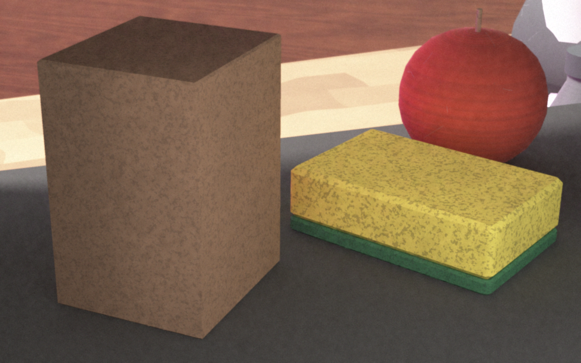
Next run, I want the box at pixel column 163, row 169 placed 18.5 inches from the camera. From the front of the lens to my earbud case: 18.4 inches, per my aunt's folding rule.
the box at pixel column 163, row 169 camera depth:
13.3 inches
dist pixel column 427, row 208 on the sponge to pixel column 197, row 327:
3.8 inches
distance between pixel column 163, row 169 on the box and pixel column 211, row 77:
1.3 inches
